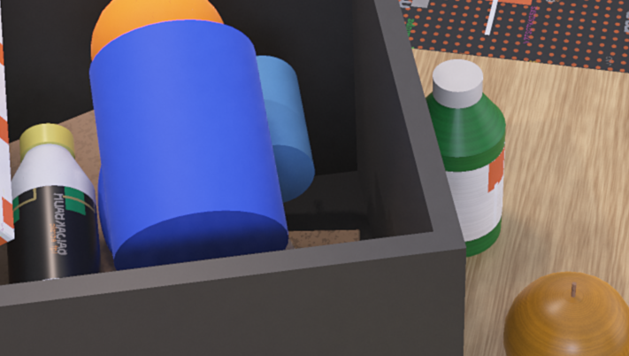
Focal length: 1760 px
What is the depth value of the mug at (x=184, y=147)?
85.5 cm.
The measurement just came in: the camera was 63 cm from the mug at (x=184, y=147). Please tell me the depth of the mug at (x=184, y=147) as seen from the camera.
63 cm.
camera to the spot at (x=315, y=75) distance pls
81.9 cm.
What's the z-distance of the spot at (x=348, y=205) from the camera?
84.8 cm.
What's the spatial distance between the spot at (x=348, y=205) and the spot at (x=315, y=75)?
6.9 cm.
